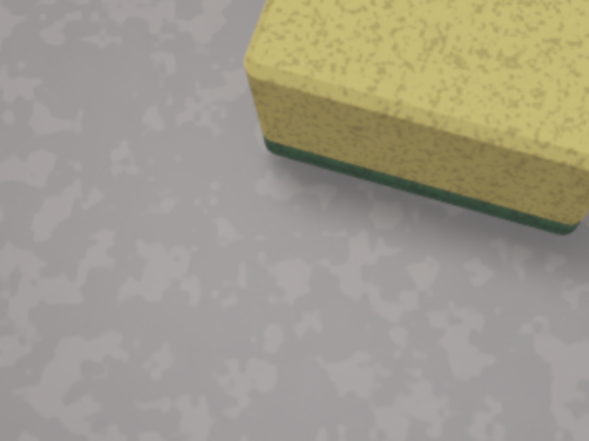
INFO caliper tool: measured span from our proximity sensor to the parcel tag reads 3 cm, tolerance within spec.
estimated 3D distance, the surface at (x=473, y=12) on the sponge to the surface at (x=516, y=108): 2.1 cm.
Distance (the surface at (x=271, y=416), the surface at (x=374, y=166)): 5.5 cm.
